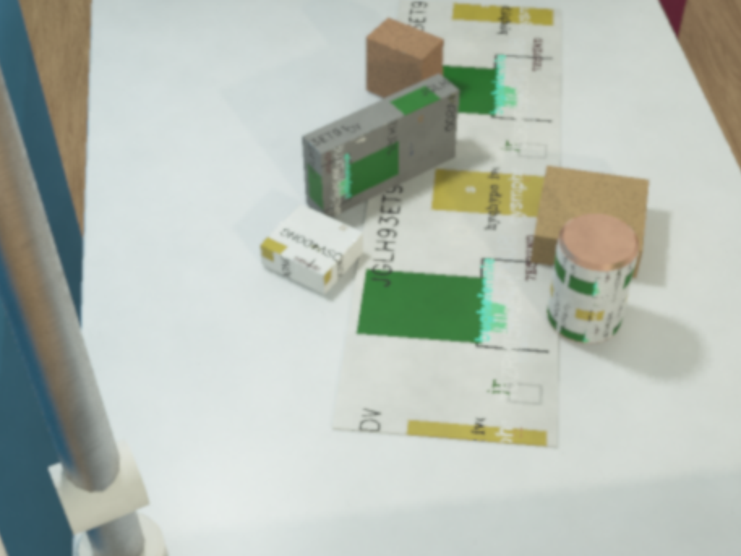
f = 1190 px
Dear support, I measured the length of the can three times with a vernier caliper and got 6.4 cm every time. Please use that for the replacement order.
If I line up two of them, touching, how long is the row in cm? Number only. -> 12.8
